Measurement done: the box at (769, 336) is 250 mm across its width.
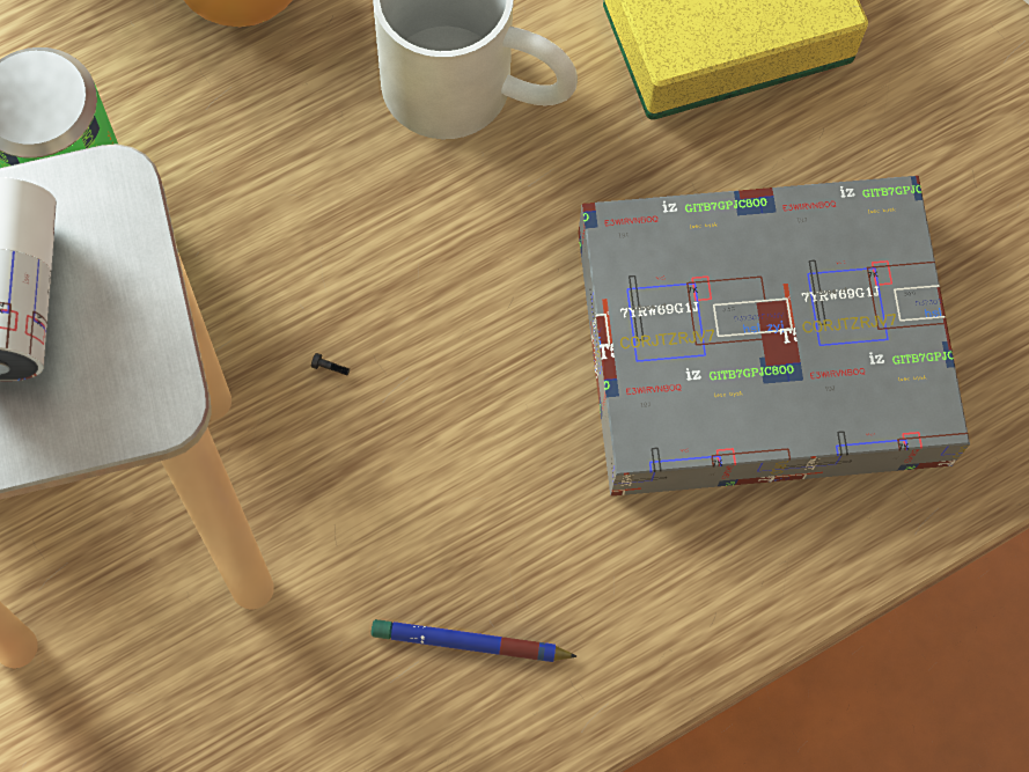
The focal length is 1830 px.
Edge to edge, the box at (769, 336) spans 250 mm.
